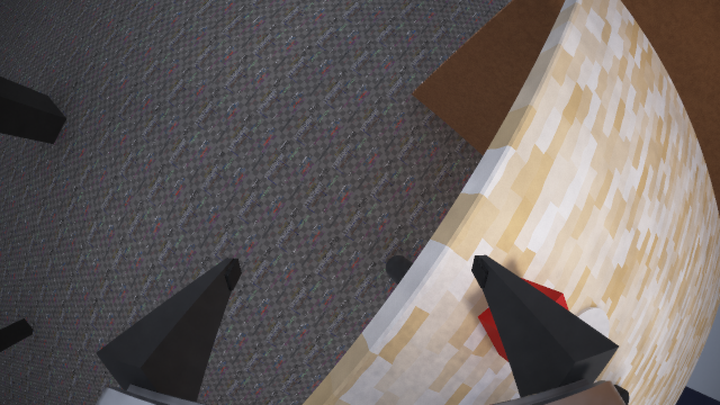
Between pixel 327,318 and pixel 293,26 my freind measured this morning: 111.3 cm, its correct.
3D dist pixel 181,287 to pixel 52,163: 85.9 cm
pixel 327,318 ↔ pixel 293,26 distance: 111.3 cm
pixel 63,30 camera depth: 80.2 cm
